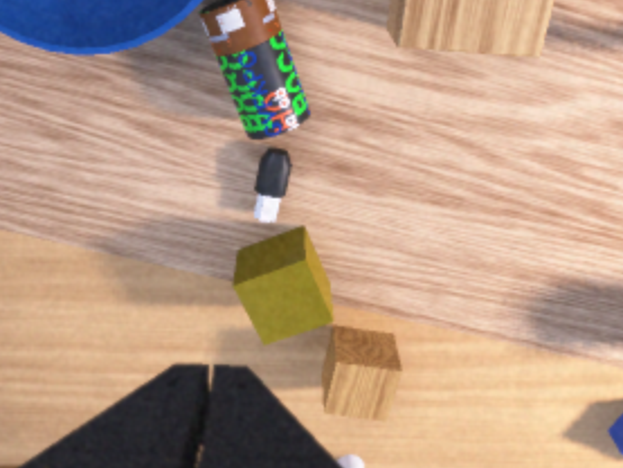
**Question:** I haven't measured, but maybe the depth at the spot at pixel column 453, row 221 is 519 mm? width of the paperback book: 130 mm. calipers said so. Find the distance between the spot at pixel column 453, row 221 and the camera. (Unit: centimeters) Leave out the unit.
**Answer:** 39.3

